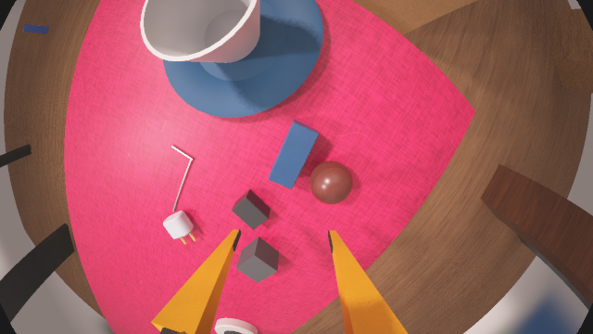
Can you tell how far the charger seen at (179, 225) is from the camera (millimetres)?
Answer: 211
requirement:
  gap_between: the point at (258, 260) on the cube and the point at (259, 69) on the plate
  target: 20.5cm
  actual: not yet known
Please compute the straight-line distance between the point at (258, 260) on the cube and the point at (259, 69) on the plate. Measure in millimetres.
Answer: 201
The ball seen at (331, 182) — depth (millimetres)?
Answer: 175
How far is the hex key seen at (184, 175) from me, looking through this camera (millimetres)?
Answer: 212
